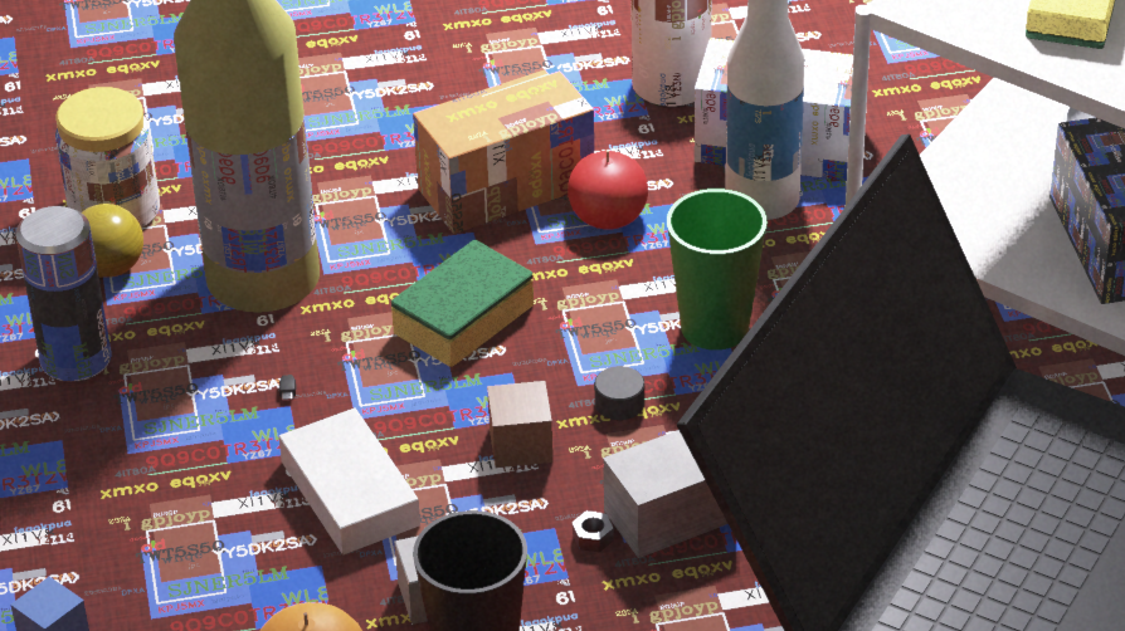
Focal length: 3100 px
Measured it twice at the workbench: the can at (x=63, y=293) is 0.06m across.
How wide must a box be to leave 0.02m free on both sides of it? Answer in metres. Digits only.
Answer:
0.1
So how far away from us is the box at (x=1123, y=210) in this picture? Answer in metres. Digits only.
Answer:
2.7
